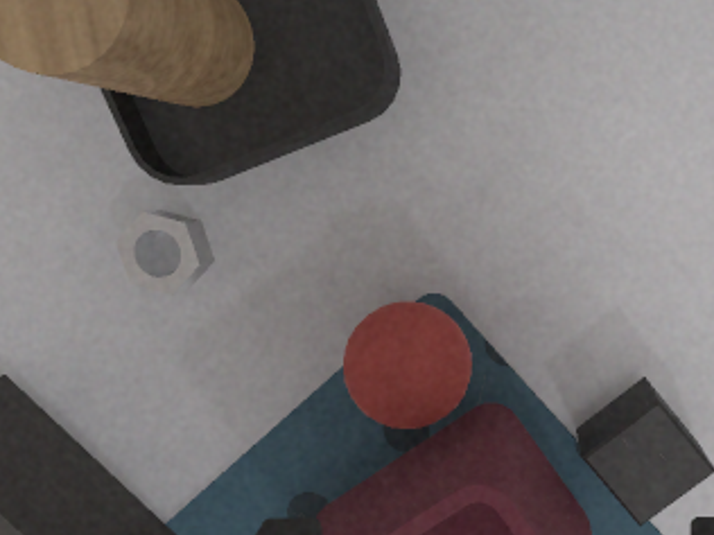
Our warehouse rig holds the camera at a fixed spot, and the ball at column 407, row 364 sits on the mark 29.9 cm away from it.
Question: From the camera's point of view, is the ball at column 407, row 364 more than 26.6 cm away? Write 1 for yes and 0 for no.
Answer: 1

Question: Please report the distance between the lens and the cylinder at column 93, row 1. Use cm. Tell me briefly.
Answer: The depth is 25.3 cm.

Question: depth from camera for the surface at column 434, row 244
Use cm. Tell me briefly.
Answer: The camera is 34.8 cm from the surface at column 434, row 244.

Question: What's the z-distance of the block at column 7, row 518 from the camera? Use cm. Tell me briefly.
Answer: Depth: 33 cm.

